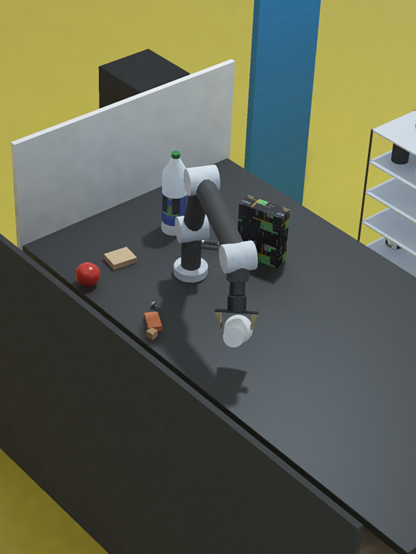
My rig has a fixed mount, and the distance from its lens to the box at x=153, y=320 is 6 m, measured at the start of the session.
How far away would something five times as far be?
Going by the figure you gave, it's 30 m.
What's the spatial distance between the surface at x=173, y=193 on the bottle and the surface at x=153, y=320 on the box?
It comes to 0.73 m.
